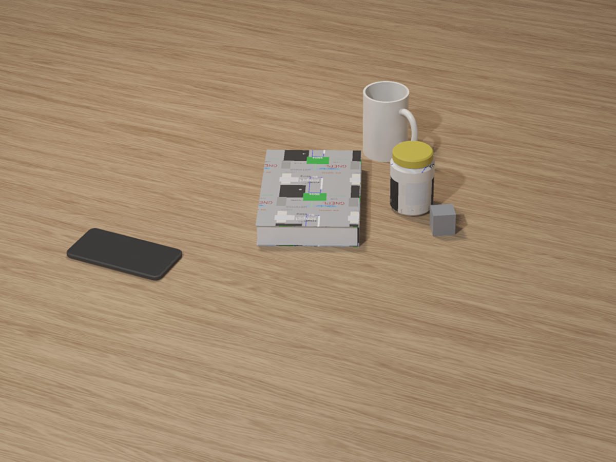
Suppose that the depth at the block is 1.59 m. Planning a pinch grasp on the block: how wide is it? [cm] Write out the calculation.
Depth = 159.0 cm (given)
Opposite edges: (429, 219), (455, 219)
Span in pixels = 455 - 429 = 26 px
Focal length ≈ 1400 px
True span = depth · span in pixels / focal length = 159.0 · 26 / 1400 = 3.0 cm
